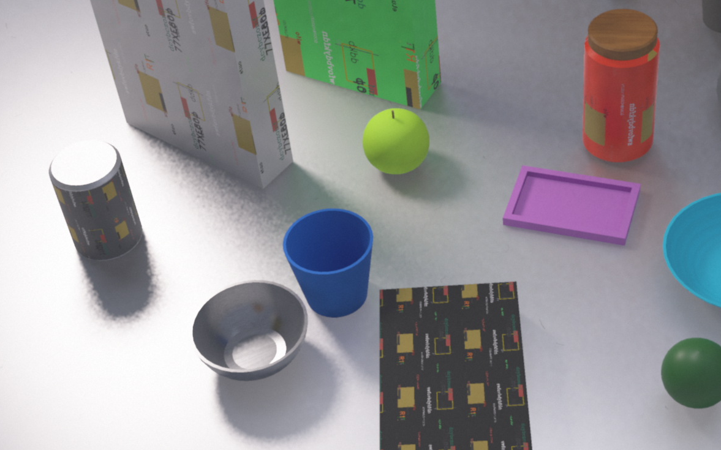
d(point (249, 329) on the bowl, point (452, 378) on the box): 8.9 in
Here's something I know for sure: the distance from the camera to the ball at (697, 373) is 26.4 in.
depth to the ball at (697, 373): 26.4 in
